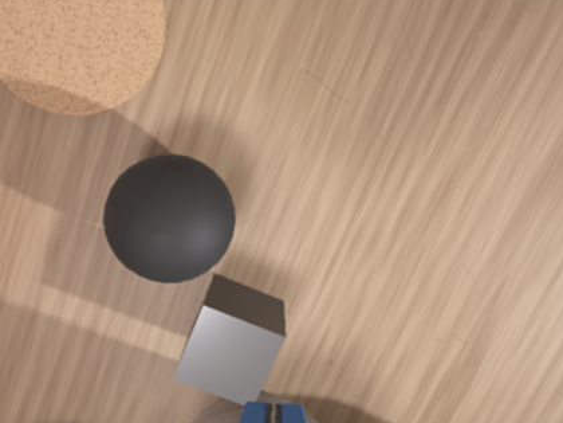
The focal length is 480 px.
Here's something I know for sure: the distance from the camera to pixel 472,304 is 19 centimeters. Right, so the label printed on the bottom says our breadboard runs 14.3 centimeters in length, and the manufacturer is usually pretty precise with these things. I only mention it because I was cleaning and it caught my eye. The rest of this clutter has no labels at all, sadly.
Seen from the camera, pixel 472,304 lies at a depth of 19 centimeters.
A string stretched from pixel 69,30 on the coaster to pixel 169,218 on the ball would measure 7.8 centimeters.
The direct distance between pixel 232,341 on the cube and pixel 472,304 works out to 9.7 centimeters.
